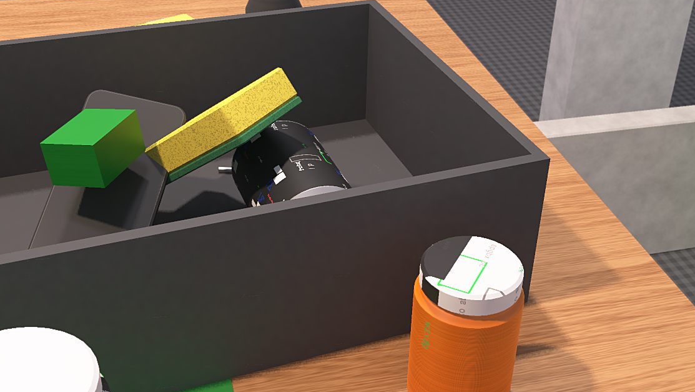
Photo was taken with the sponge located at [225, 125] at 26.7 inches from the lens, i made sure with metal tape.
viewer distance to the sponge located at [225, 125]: 26.7 inches.
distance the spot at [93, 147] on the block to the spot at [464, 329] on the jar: 12 inches.
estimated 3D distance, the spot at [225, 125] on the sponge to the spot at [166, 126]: 4 inches.
